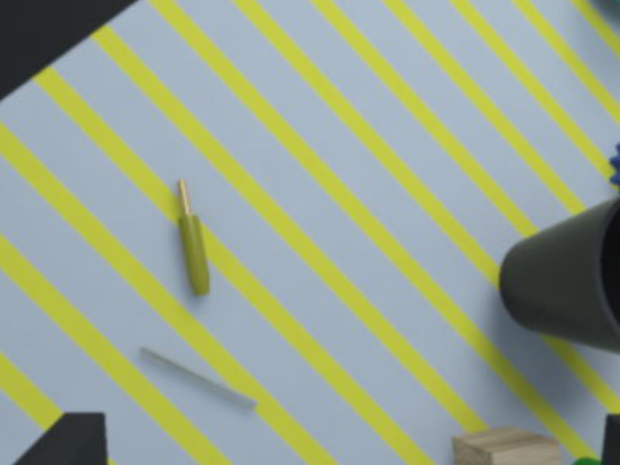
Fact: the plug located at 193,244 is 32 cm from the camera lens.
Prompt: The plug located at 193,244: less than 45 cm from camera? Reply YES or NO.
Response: YES

